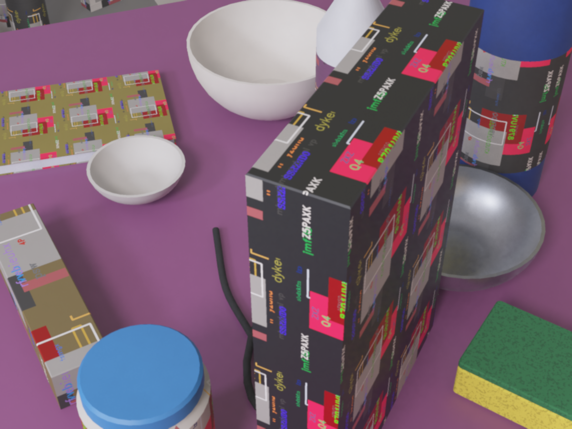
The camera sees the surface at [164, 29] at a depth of 1039mm.
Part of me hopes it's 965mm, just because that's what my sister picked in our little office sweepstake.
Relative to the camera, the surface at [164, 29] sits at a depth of 1039mm.
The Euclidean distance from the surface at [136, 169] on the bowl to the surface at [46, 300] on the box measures 205mm.
